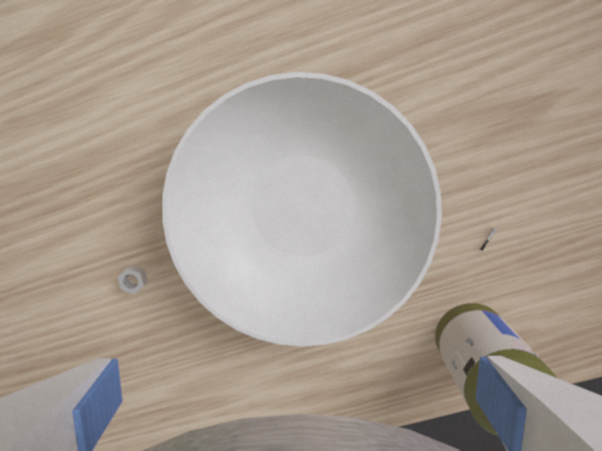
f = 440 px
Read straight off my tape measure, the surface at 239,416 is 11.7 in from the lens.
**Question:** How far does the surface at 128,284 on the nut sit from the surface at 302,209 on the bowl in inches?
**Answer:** 4.7

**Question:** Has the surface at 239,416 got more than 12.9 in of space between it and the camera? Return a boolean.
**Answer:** False

